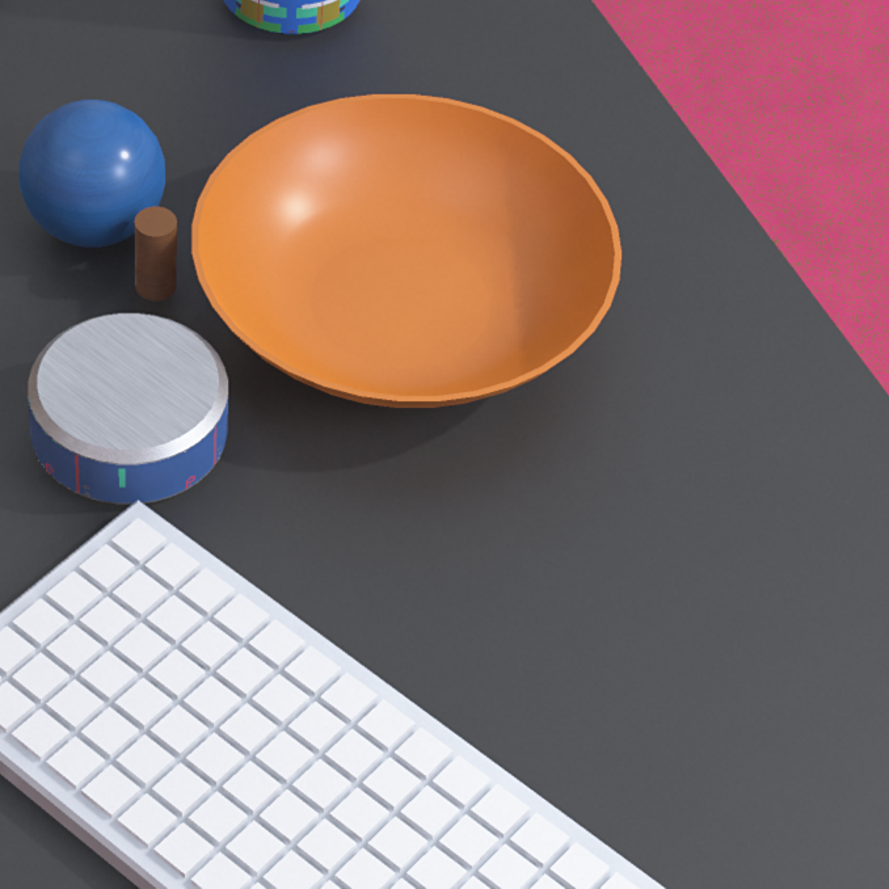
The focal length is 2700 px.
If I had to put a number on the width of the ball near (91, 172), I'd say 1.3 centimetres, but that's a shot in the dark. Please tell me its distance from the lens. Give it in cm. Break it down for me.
Real size ≈ 6.0 cm
Edges: (37, 126), (138, 213)
Size in the image = √((138 − 37)² + (213 − 126)²) = 133 px
Distance = focal length × real size ÷ size in the image = 2700 × 6.0 ÷ 133 = 121.8 cm
